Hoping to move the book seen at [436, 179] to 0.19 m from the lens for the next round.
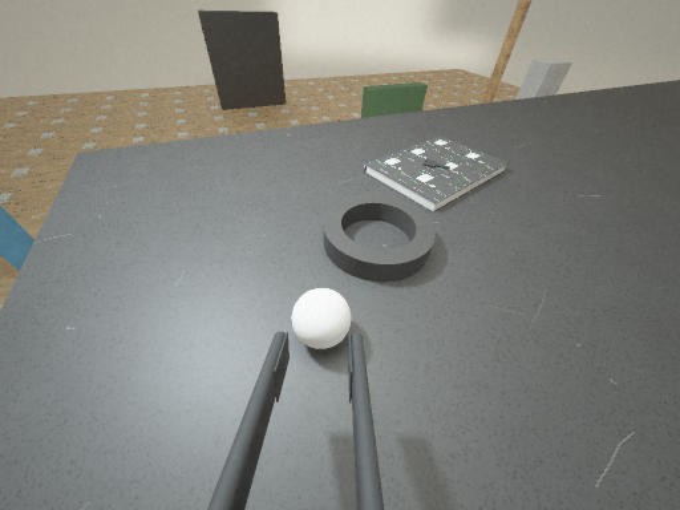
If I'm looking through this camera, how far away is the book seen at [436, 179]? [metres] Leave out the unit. 0.364
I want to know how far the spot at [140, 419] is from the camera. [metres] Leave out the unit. 0.167
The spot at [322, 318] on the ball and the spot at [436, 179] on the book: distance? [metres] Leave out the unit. 0.274
